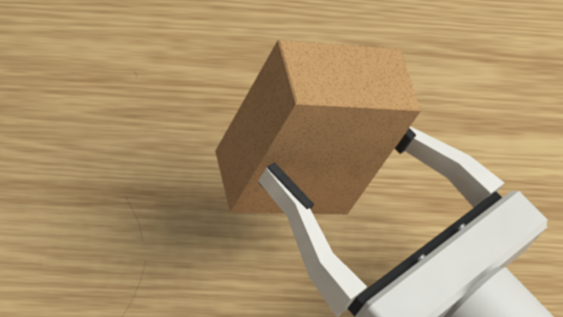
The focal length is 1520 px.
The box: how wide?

9.4cm

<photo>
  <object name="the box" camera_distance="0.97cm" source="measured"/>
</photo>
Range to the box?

That 0.97cm doesn't fit this picture. I'd estimate 73cm.

